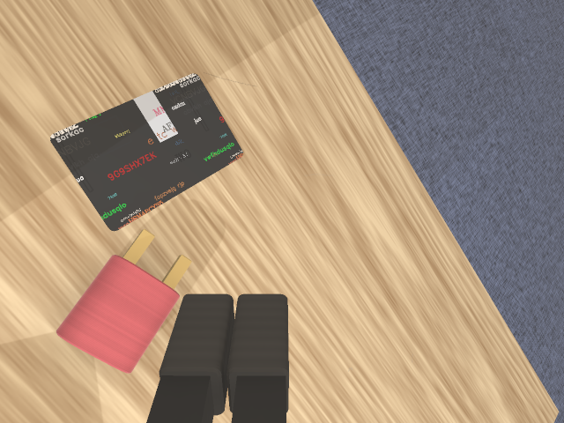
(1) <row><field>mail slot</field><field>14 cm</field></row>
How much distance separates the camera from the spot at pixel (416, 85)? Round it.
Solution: 162 cm
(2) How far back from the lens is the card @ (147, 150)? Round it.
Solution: 22 cm
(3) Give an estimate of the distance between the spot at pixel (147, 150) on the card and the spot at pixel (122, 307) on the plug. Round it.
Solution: 8 cm
